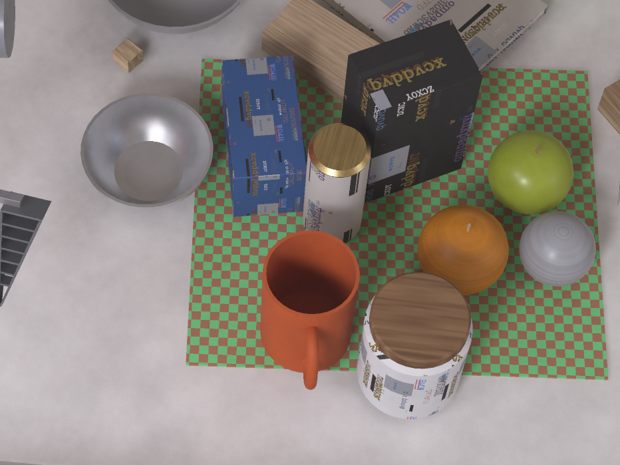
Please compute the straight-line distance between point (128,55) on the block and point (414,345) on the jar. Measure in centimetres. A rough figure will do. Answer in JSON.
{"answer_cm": 44}
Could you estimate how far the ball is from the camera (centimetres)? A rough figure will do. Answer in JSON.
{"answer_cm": 153}
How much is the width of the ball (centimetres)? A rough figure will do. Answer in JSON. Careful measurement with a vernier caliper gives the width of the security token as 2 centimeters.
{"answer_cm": 6}
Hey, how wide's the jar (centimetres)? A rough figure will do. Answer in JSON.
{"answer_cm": 9}
